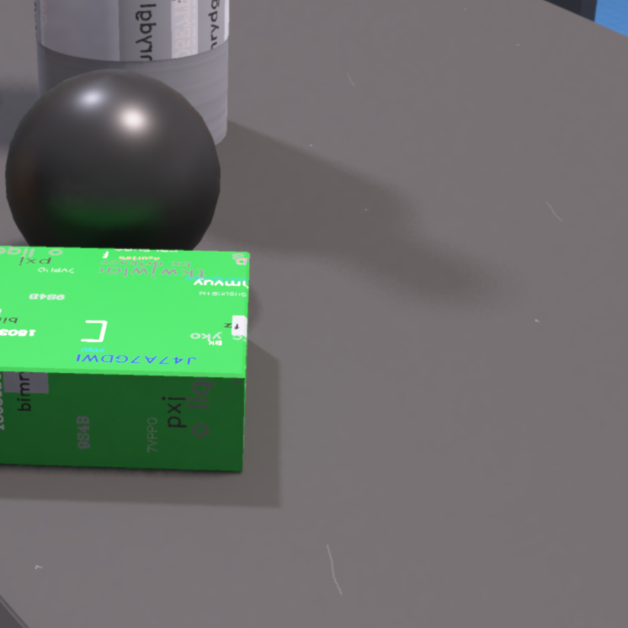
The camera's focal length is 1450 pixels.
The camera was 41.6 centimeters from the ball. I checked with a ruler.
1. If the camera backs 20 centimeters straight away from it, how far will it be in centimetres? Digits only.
61.6
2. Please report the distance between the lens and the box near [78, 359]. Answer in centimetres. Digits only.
35.4
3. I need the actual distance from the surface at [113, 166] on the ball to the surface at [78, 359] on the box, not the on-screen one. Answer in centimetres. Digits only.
8.2
